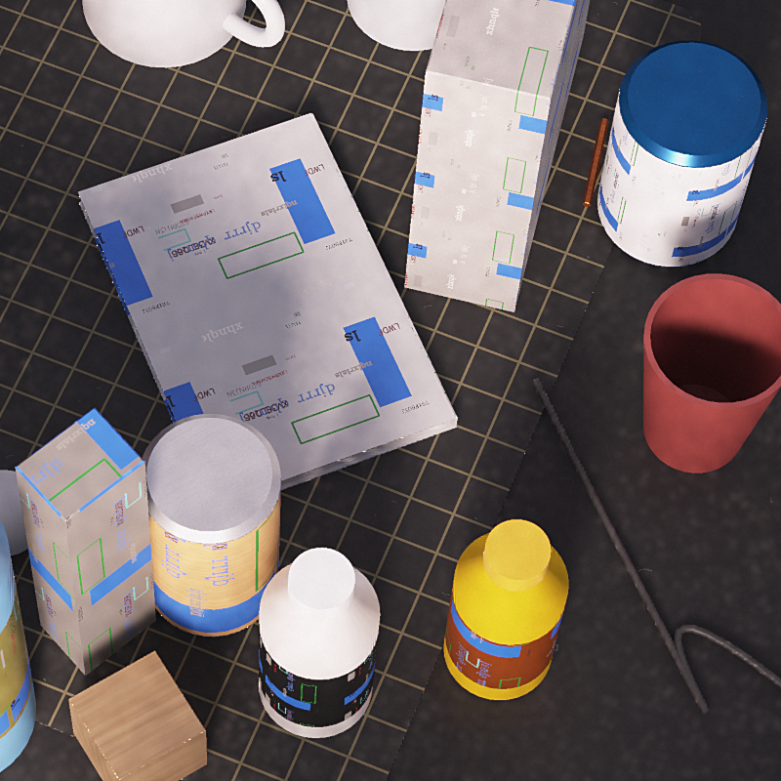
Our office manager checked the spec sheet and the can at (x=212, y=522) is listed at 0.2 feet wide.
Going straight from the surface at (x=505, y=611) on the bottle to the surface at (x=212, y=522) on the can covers 0.5 feet.
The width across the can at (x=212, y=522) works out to 0.2 feet.
